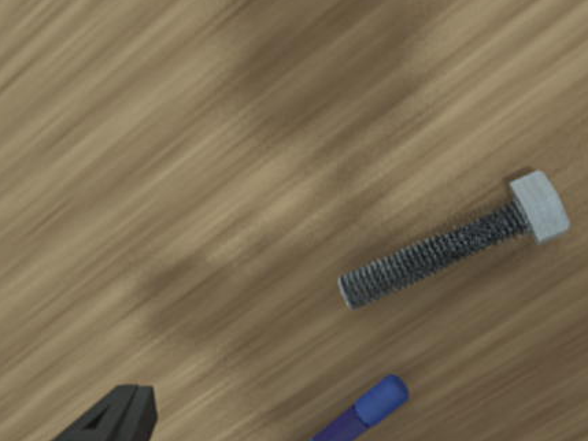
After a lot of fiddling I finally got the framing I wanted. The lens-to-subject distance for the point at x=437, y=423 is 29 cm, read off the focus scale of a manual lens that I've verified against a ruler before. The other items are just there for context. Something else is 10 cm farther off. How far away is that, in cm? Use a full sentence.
It works out to 39 cm.
